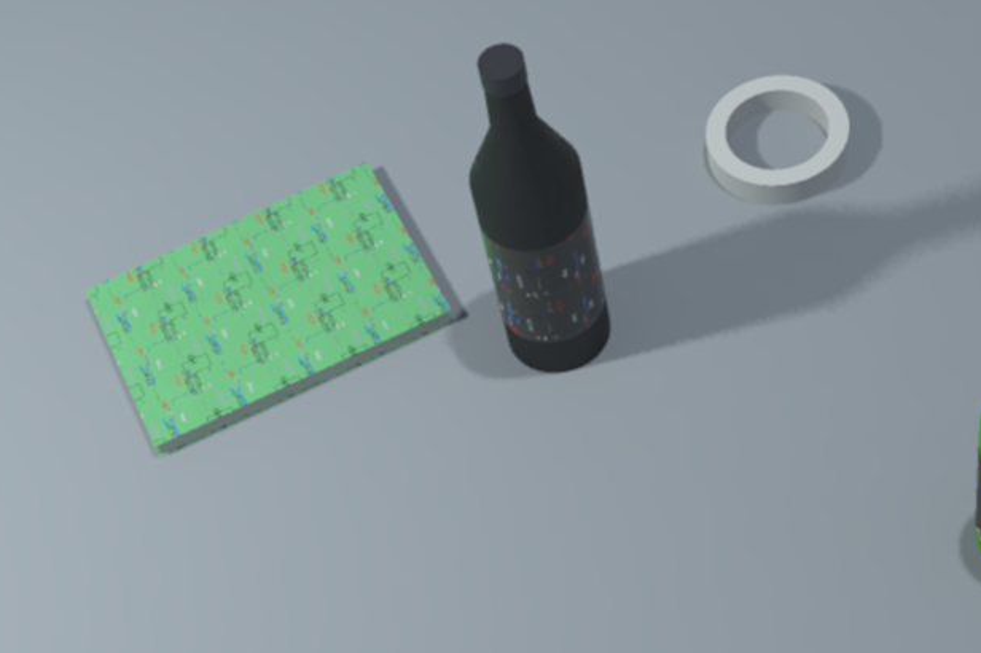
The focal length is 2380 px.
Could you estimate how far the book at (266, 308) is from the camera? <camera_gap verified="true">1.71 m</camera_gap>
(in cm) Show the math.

Distance from the camera = 171.0 cm (from the question)
Answer: 171.0 cm
